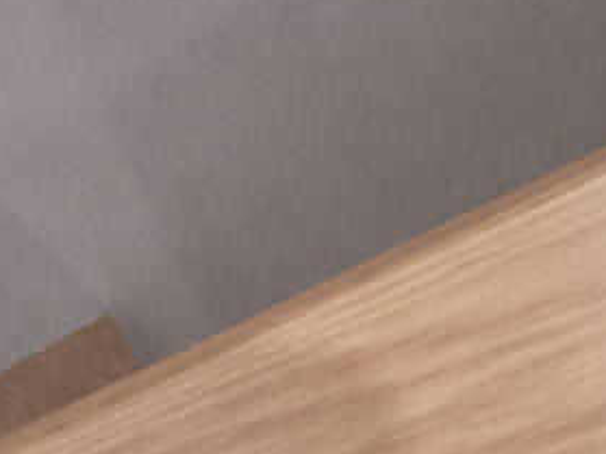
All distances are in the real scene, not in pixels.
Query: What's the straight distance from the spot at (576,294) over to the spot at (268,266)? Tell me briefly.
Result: About 88 cm.
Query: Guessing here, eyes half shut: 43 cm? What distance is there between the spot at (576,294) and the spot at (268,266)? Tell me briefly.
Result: Around 88 cm.
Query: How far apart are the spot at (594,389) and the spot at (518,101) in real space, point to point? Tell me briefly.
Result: Just about 83 cm.
